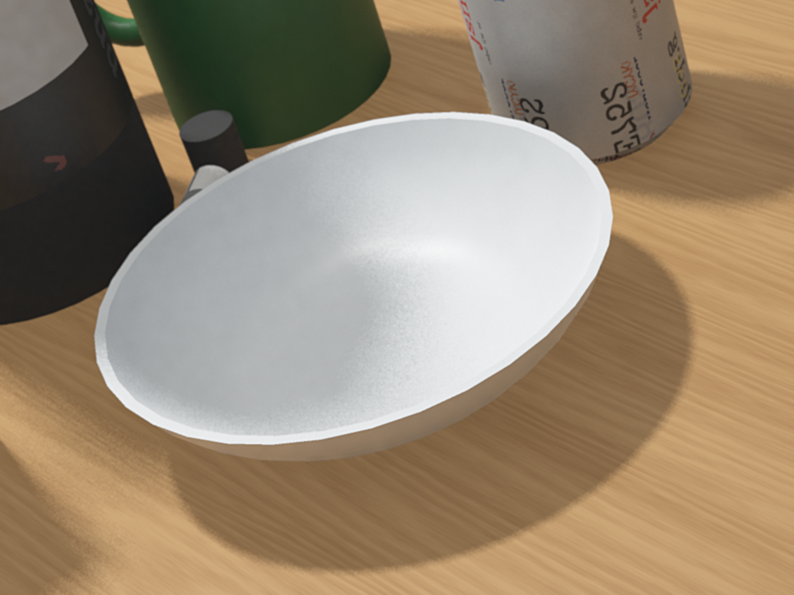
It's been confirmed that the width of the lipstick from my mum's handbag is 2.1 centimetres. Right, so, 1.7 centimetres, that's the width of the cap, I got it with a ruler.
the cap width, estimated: 1.7 centimetres
